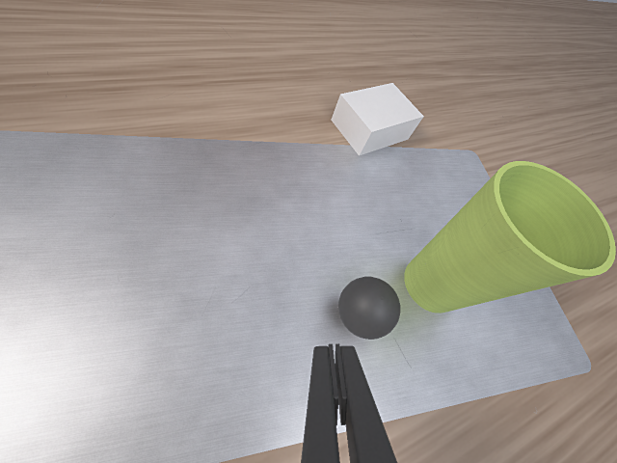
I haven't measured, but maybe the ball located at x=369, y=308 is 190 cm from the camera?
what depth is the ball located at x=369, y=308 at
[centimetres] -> 17.9
